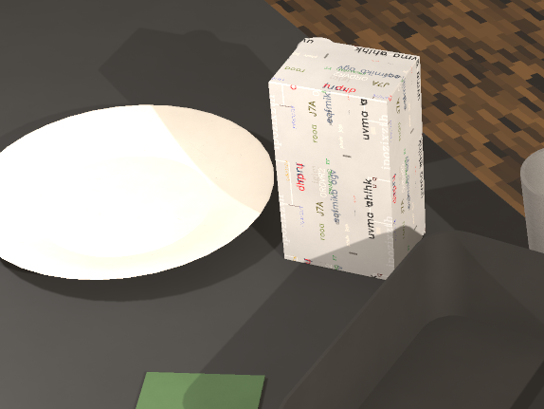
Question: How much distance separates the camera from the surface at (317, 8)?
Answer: 312 centimeters

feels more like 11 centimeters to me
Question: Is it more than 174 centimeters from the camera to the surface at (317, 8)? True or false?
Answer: True

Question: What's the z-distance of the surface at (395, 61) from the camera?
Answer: 129 centimeters

